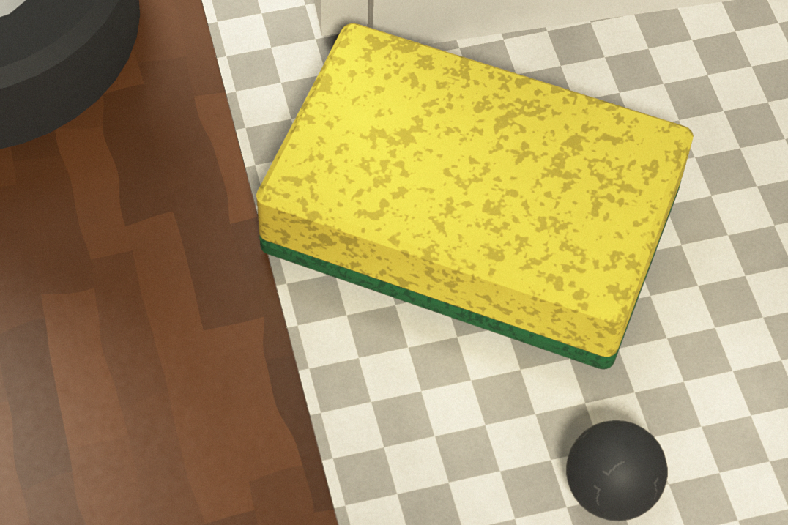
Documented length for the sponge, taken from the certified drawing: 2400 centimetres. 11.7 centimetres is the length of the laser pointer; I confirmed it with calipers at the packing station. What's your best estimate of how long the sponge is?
2400 centimetres can't be right. It looks like about 10.4 centimetres.
